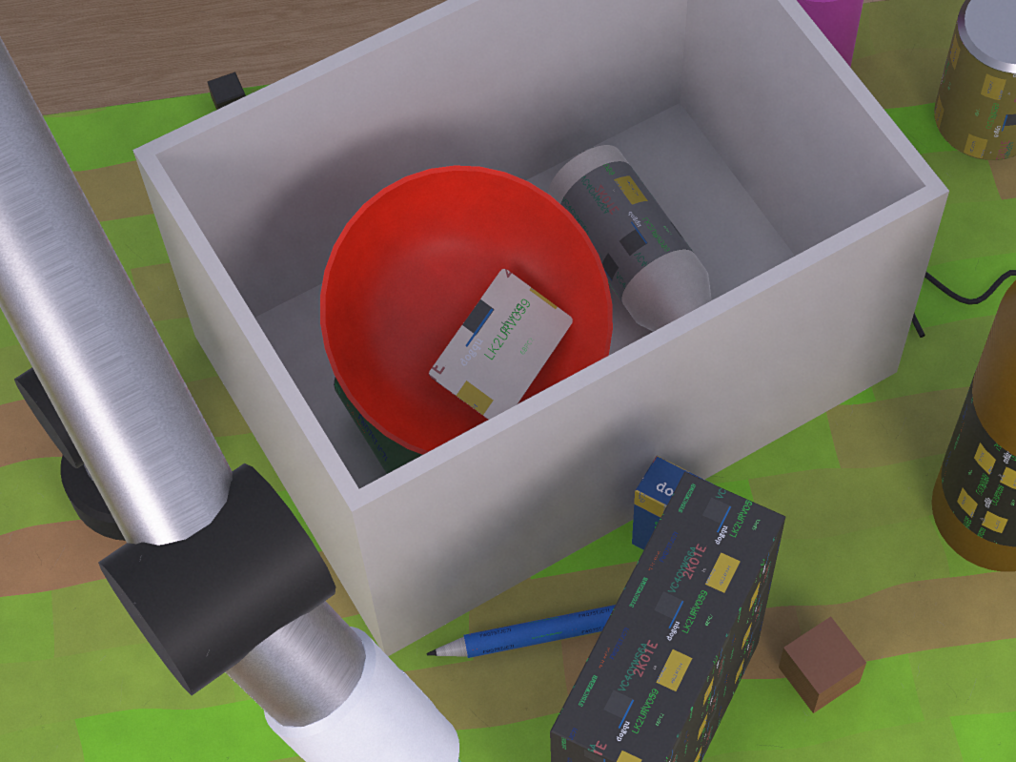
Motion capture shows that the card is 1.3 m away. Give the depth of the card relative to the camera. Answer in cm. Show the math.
Depth = 130.0 cm (as stated)
Answer: 130.0 cm
